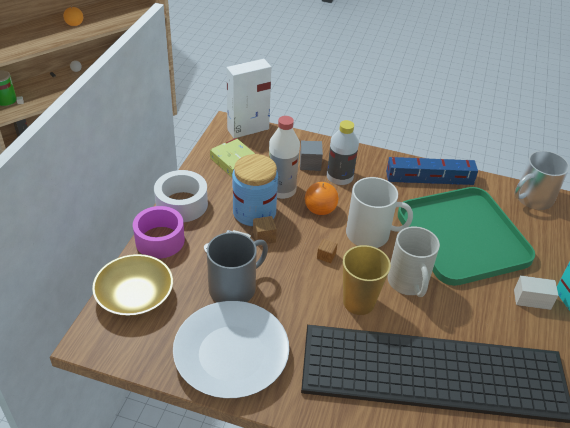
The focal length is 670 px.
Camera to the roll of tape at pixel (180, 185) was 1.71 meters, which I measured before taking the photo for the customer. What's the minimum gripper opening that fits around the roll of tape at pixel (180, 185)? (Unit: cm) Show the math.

Distance from the camera ≈ 171.0 cm (your figure)
Opposite edges: (154, 197), (207, 195)
Size in the image = √((207 − 154)² + (197 − 195)²) = 53 px
Actual size = distance from the camera × size in the image / focal length = 171.0 × 53 / 670 = 13.5 cm
